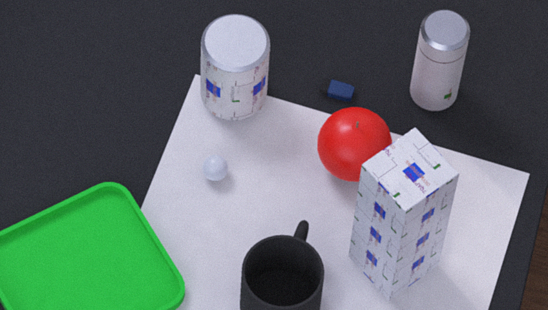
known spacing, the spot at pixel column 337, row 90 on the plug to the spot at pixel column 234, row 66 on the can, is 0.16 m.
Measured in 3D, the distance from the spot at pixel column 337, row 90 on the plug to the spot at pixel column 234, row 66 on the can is 0.16 m.
